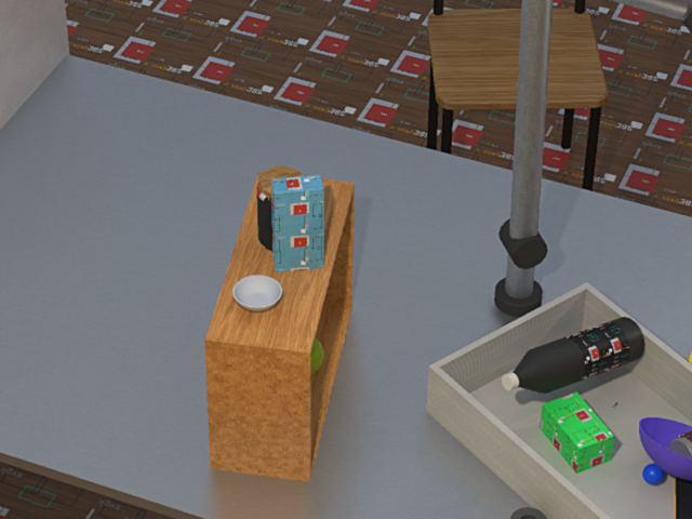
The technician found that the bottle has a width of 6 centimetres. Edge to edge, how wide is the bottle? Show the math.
Real size ≈ 6.0 cm (as stated)
Answer: 6.0 cm
